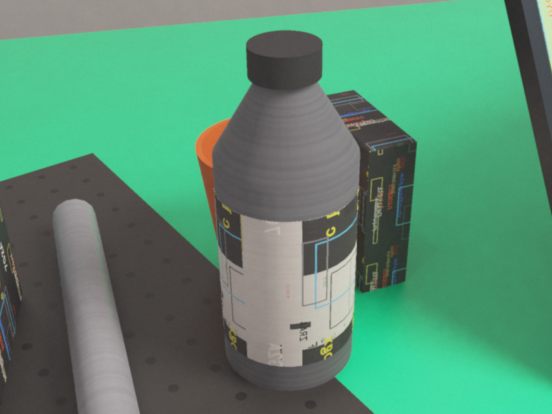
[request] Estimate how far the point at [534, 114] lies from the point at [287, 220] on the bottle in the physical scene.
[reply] 11.2 centimetres.
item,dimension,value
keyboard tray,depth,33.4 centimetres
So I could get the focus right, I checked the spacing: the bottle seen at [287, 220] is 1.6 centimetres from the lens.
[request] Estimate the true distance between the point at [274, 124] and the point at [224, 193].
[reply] 3.7 centimetres.
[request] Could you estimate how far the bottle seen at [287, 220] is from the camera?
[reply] Roughly 31.5 centimetres. The 1.6 centimetres figure must have the wrong number or unit.
